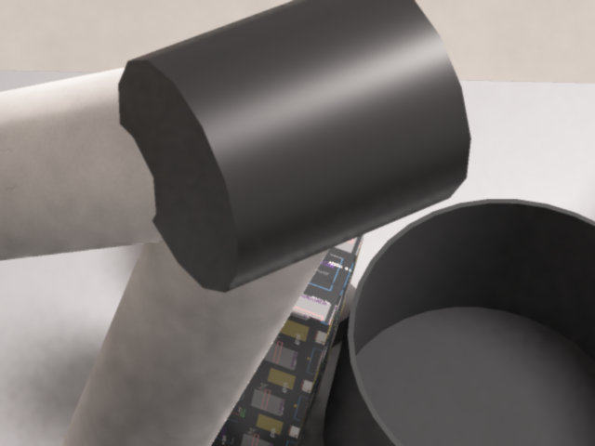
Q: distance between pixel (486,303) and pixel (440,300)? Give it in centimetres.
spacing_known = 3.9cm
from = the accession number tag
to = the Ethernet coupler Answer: 3.1cm
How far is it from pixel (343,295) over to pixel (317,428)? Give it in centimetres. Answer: 14.7cm
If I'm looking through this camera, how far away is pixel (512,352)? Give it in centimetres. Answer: 135.2cm
